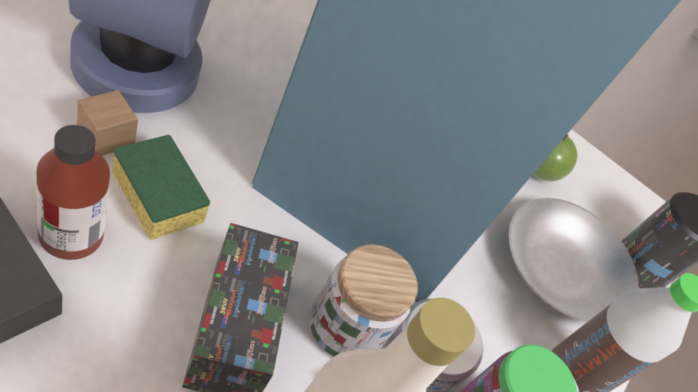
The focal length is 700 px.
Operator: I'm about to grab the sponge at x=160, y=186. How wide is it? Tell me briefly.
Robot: Probably around 66mm.
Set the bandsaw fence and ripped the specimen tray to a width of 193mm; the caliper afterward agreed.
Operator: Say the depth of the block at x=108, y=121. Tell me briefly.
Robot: Roughly 681mm from the viewpoint.
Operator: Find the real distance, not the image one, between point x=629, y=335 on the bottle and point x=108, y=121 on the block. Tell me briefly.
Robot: Around 522mm, point to point.
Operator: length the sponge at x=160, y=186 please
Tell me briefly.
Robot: around 97mm
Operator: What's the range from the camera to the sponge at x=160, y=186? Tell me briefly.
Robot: Around 664mm.
